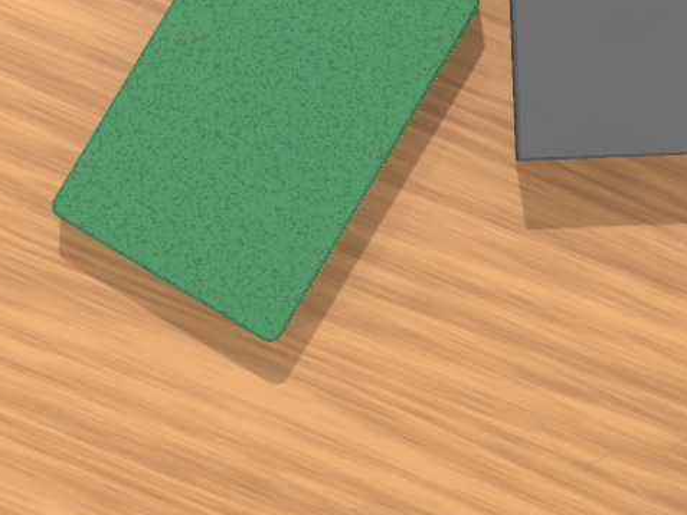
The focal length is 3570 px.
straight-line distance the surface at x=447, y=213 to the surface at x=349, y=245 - 0.03 metres
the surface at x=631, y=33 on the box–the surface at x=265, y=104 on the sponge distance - 0.1 metres
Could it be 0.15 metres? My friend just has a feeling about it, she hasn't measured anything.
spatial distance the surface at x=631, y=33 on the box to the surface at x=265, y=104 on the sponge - 0.1 metres
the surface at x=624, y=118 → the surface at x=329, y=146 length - 0.08 metres
